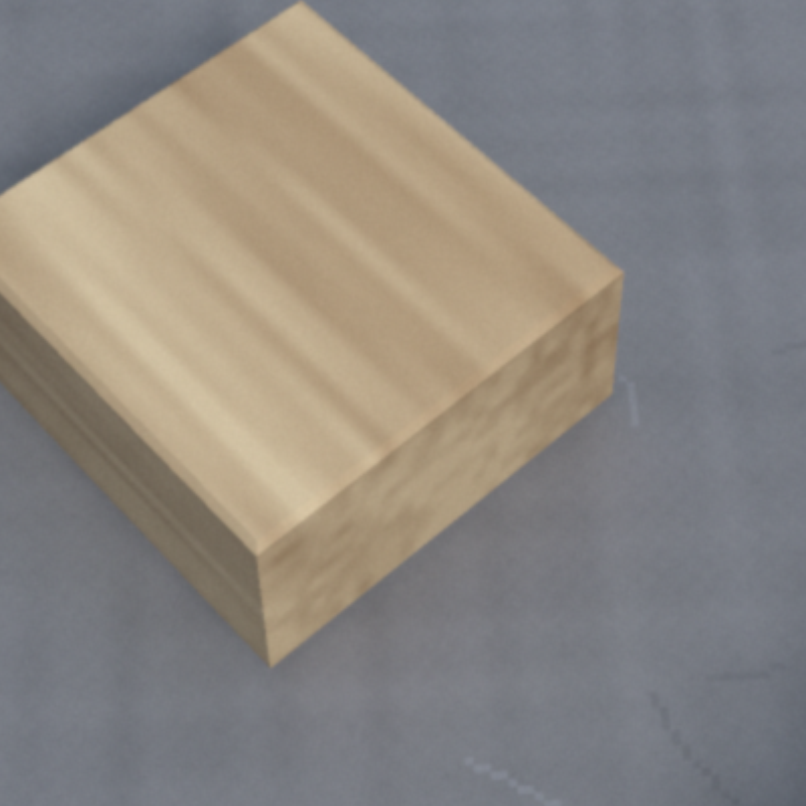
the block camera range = 0.195 metres
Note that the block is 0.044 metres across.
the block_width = 0.044 metres
